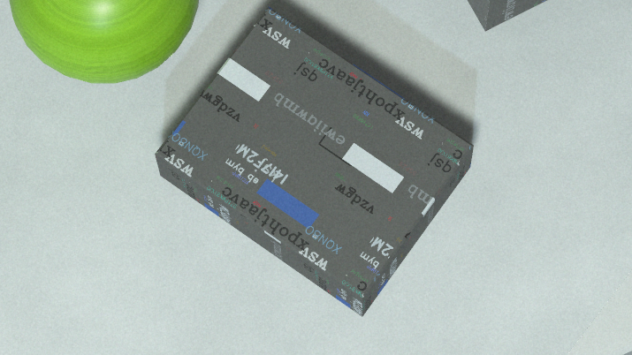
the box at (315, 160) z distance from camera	86 centimetres
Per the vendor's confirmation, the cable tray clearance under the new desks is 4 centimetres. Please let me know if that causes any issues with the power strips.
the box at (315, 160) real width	9 centimetres
